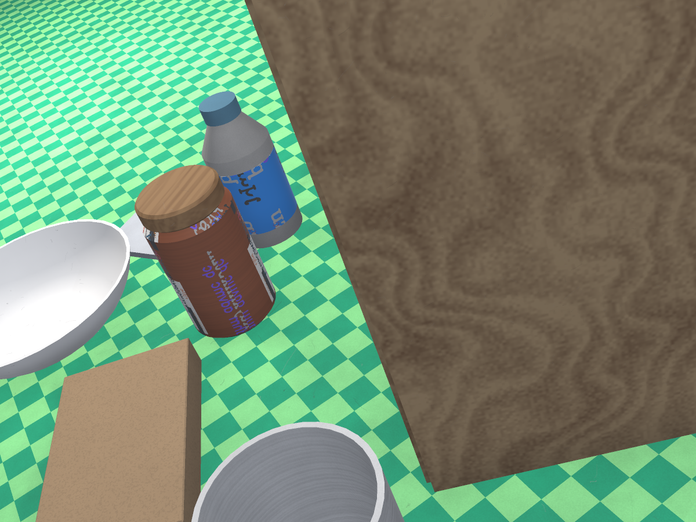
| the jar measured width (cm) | 6 |
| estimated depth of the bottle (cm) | 63 |
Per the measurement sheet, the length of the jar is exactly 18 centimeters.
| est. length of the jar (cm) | 18 |
